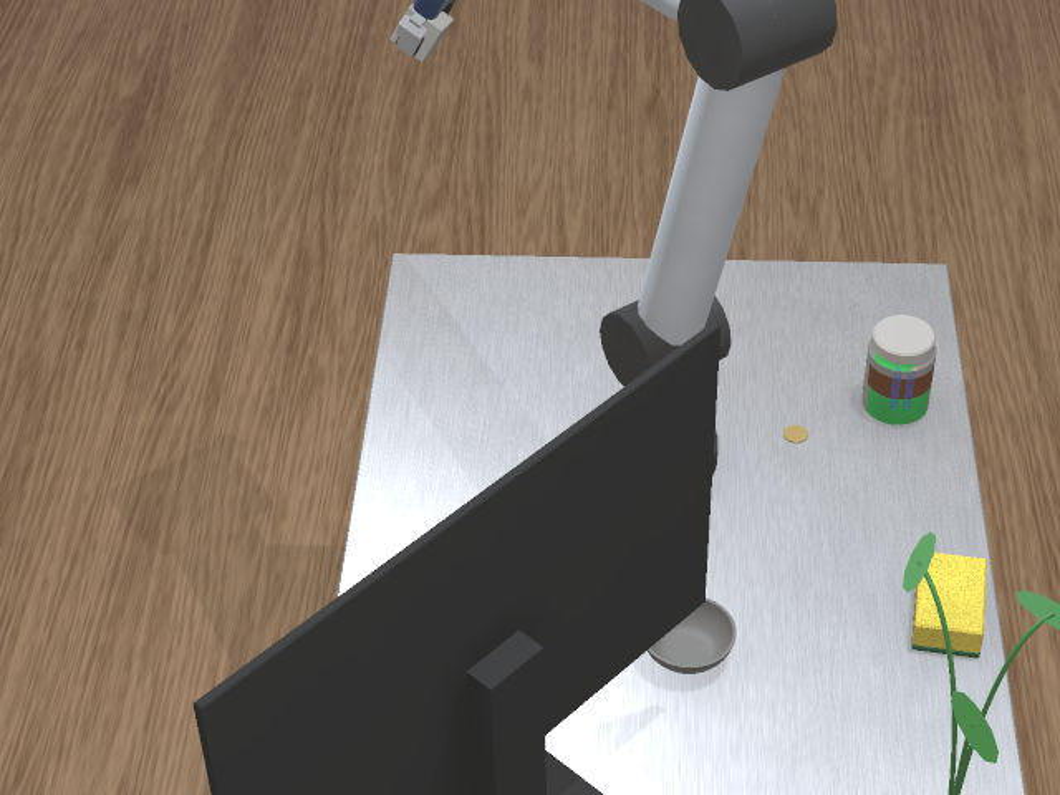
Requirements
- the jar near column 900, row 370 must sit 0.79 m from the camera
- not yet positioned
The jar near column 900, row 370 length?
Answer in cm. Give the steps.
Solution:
Distance: about 208.1 cm
Edges: (891, 422), (907, 316)
Size in the image = sqrt((907 - 891)^2 + (422 - 316)^2) = 107 px
Focal length: about 2080 px
Physical size = distance * size in the image / focal length = 208.1 * 107 / 2080 = 10.7 cm
